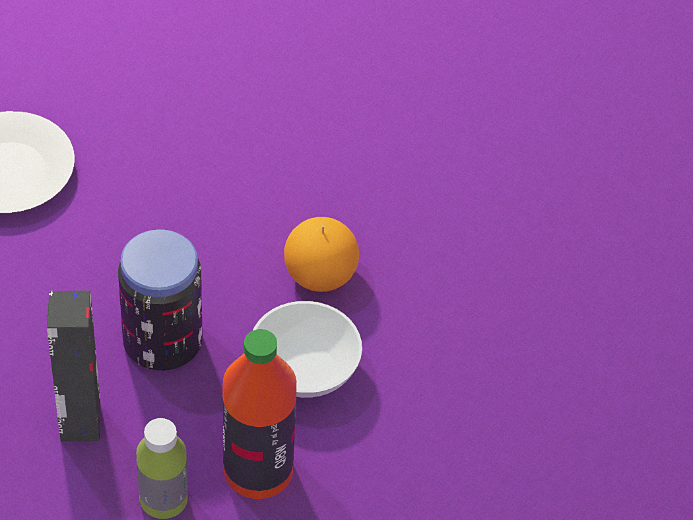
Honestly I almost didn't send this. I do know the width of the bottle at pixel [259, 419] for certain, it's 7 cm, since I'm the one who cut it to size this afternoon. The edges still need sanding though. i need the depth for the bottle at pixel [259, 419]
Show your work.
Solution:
True span = 7.0 cm (as stated)
Edge pixels: (223, 413), (295, 413)
Apparent span = 295 - 223 = 72 px
Focal length ≈ 2030 px
Distance = focal length * true span / apparent span = 2030 * 7.0 / 72 = 197.4 cm
